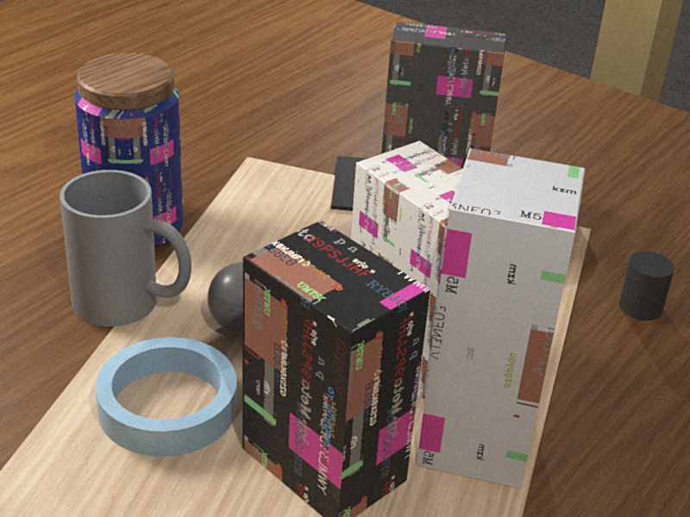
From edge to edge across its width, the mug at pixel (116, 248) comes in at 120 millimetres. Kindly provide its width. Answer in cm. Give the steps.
Actual span ≈ 12.0 cm (as stated)
No estimate is needed, so the answer is 12.0 cm.
